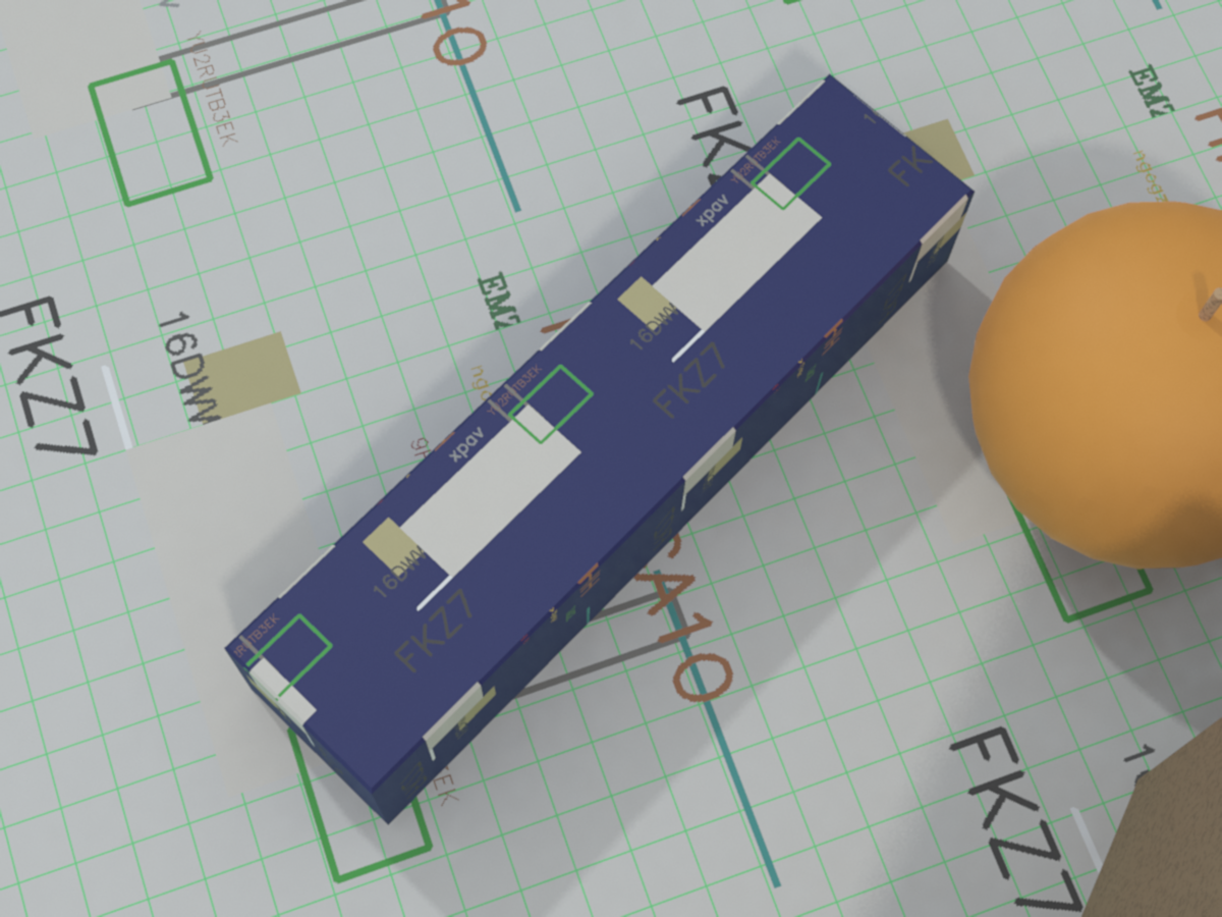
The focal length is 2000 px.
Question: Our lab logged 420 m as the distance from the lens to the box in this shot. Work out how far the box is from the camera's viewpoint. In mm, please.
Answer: About 418 mm, going by the photo. Is 420 m a typo?

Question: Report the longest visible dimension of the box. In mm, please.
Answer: It measures roughly 185 mm.

